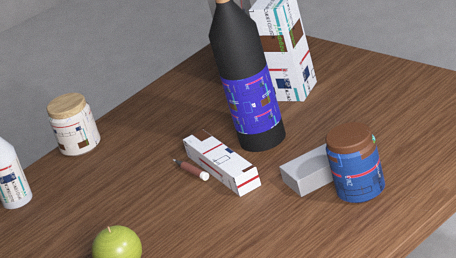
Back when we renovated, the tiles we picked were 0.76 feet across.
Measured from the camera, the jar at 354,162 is 7 feet away.
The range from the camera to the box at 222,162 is 8 feet.
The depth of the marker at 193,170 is 8 feet.
